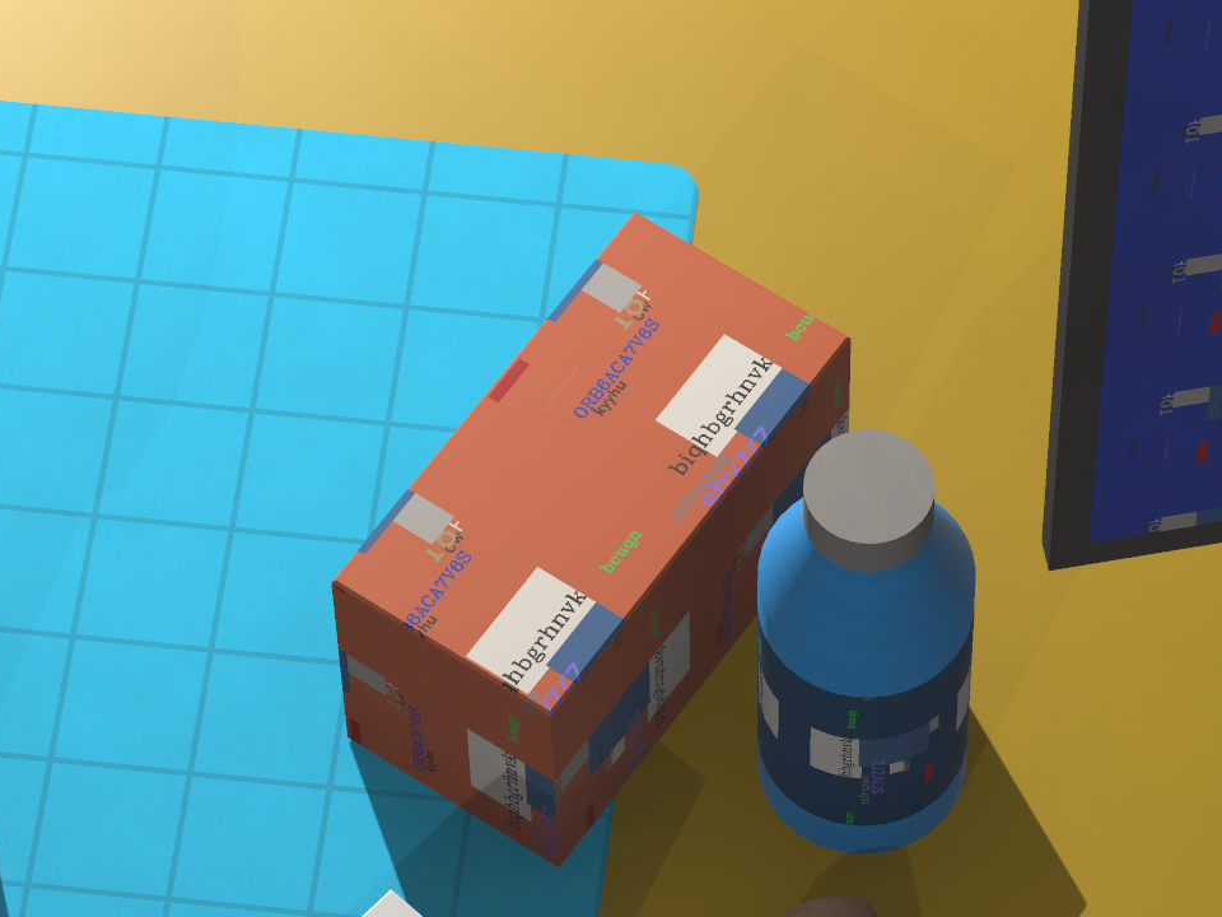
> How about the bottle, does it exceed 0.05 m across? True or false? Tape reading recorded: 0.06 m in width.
True
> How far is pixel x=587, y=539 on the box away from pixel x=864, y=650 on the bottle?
0.09 m
